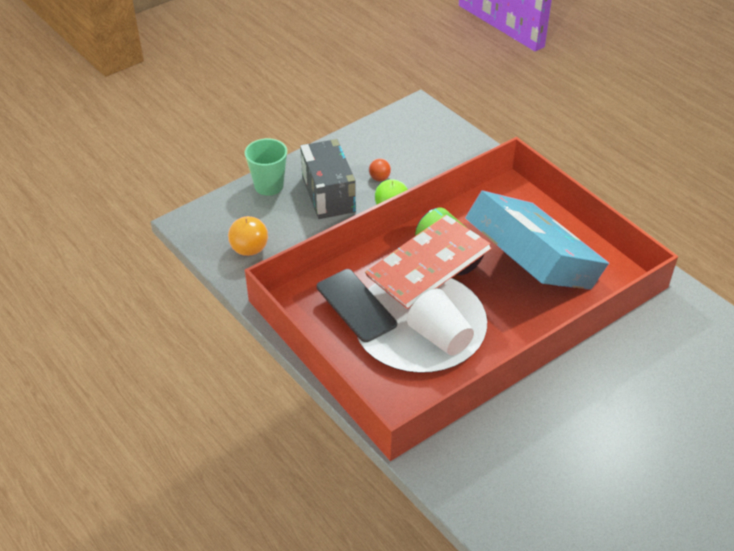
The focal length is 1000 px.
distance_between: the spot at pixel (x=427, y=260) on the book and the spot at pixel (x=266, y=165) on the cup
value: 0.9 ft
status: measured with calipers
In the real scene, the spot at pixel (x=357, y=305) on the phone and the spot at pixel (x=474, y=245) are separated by 0.5 ft, point to point.
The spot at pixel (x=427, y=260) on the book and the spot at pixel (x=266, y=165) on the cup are 0.9 ft apart.
